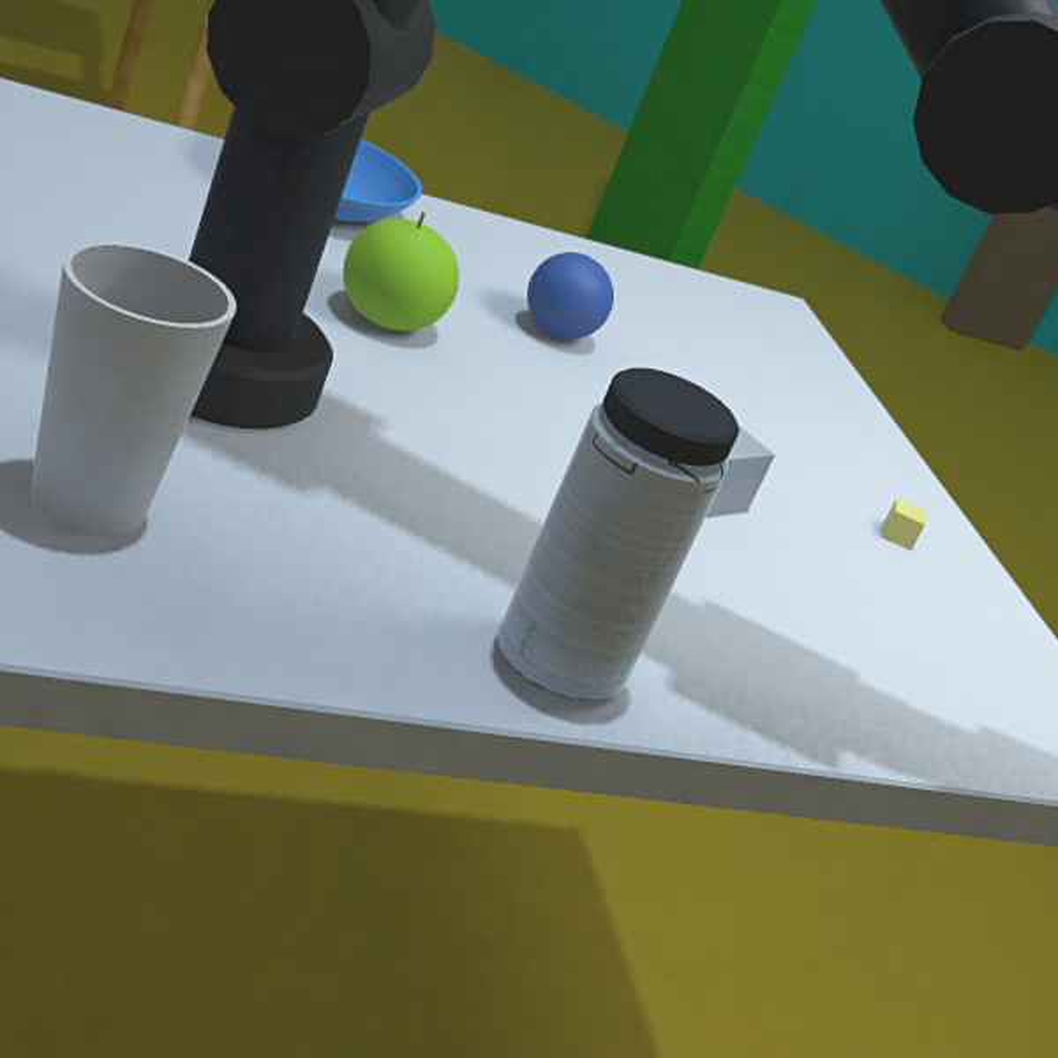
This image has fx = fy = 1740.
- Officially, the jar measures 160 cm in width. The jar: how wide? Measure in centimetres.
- It looks closer to 6.2 cm, so I'd double-check that 160 cm.
